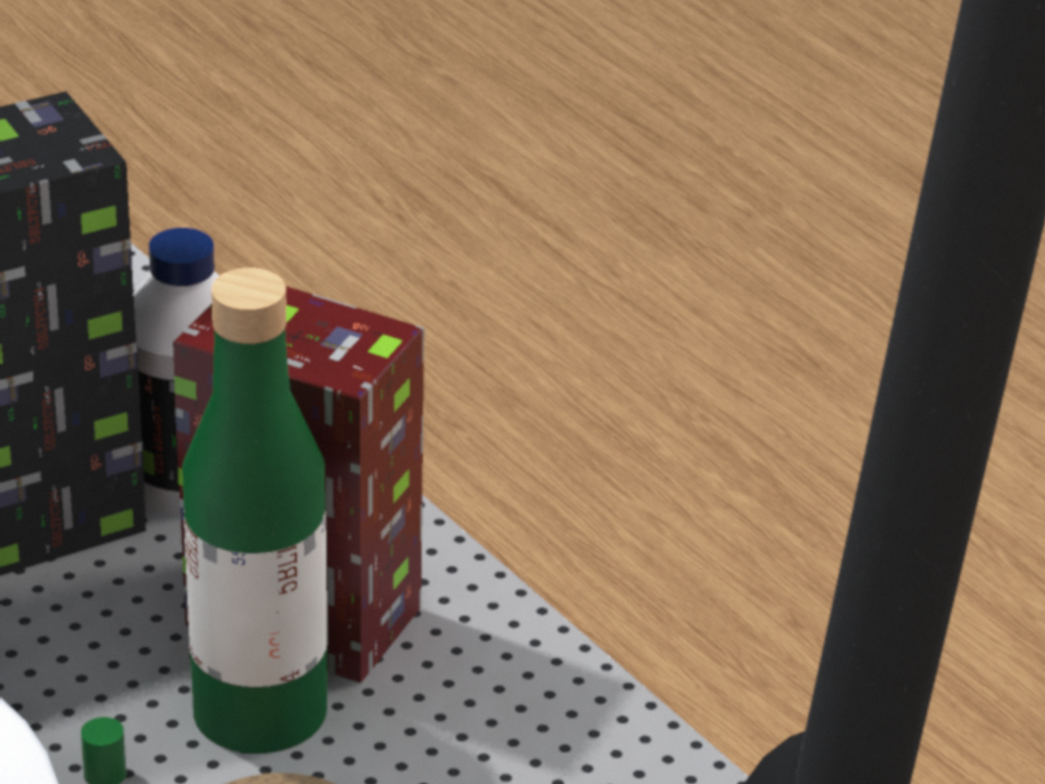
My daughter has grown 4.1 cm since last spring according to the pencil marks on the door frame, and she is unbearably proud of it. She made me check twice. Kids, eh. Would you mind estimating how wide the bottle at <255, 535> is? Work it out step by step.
Depth ≈ 142.2 cm
Opposite edges: (183, 512), (324, 508)
Span in pixels = sqrt((324 - 183)^2 + (512 - 508)^2) = 141 px
Focal length ≈ 3340 px
Physical span = depth * span in pixels / focal length = 142.2 * 141 / 3340 = 6.0 cm
